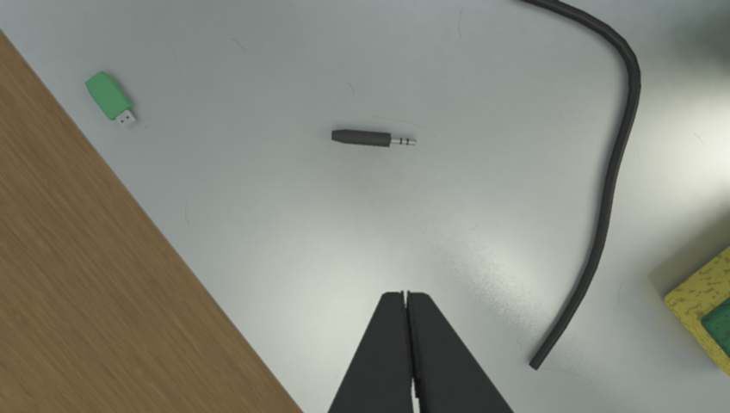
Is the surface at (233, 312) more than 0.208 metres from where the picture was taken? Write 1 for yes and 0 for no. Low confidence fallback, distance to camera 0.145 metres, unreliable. 1.
